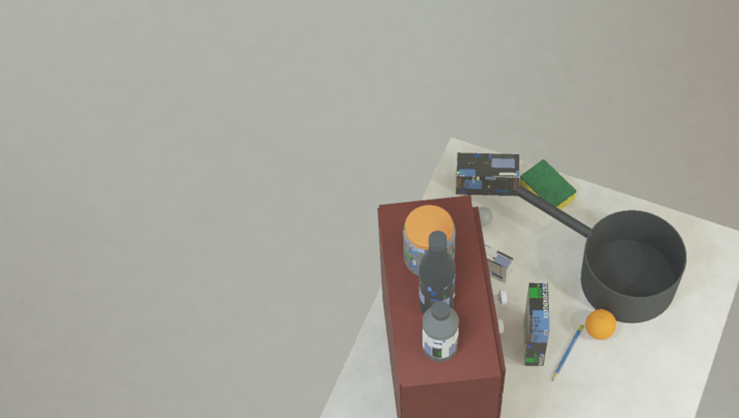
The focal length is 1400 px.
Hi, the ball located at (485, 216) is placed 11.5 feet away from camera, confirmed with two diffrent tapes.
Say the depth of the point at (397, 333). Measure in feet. 9.6 feet.
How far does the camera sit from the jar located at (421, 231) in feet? 9.5 feet.
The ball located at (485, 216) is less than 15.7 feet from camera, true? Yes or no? Yes.
